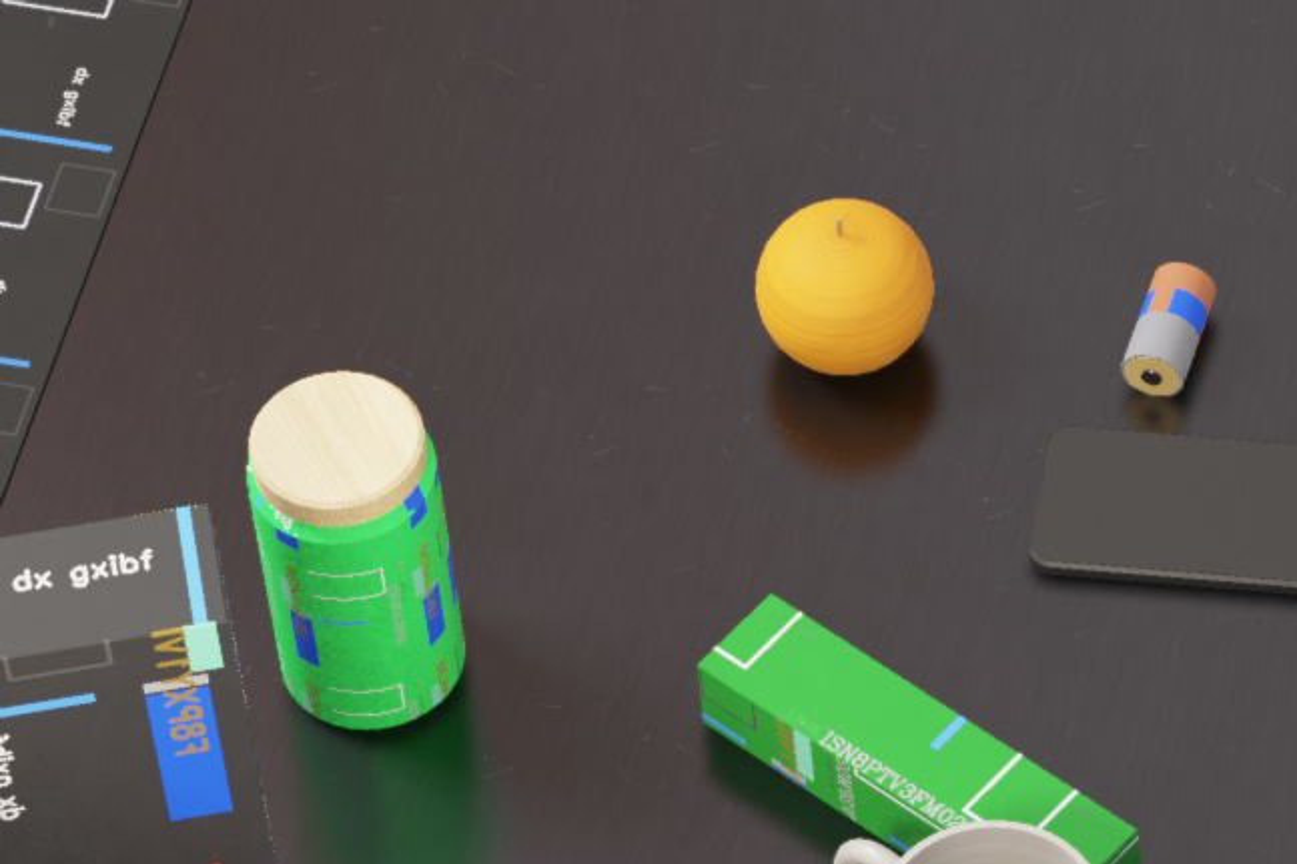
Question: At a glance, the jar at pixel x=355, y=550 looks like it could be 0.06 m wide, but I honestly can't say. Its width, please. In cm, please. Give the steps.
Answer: Depth ≈ 342.7 cm
Edges: (262, 567), (446, 533)
Size in the image = √((446 - 262)² + (567 - 533)²) = 187 px
Focal length ≈ 8880 px
Physical size = depth × size in the image / focal length = 342.7 × 187 / 8880 = 7.2 cm
